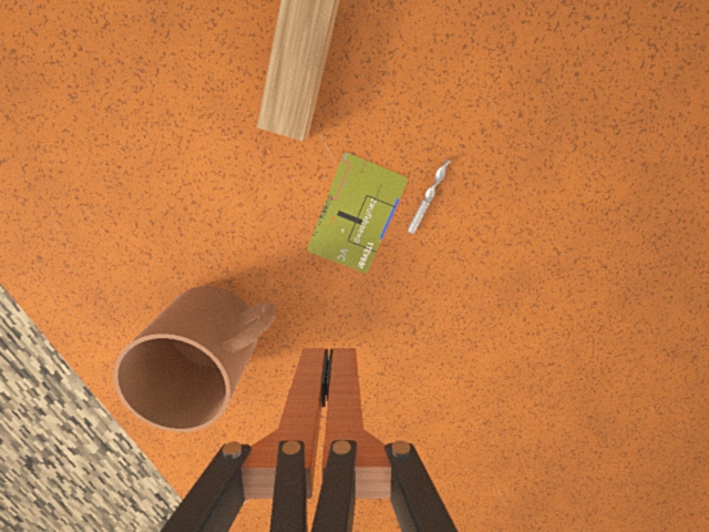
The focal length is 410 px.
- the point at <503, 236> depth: 13.2 inches.
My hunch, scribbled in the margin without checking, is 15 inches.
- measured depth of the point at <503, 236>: 13.2 inches.
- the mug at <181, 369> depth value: 14.2 inches.
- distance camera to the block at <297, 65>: 10.6 inches.
